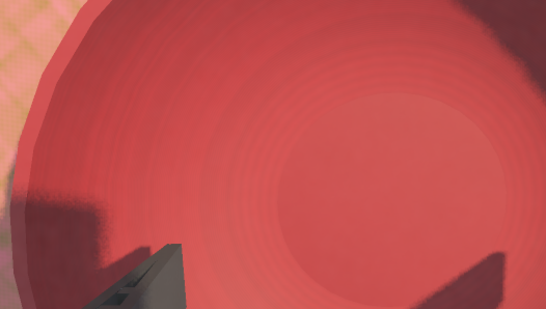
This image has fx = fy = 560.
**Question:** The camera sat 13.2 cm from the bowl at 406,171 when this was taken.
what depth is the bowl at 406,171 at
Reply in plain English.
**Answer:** 13.2 cm from the camera.

